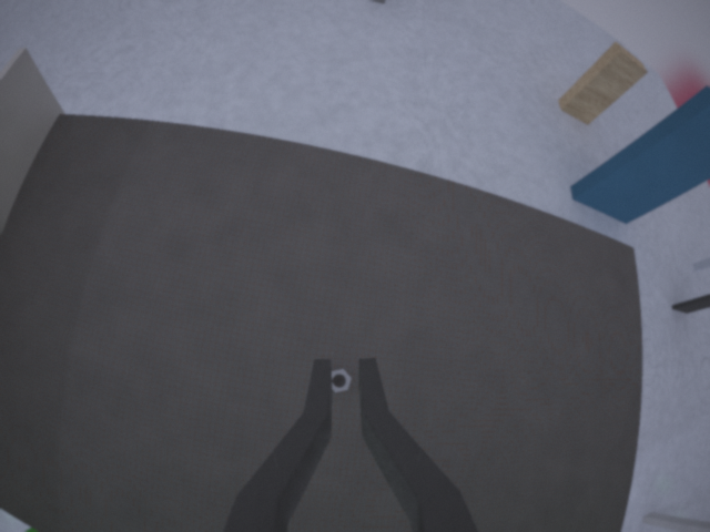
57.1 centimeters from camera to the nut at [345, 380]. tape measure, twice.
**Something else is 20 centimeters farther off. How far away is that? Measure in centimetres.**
77.1 centimeters

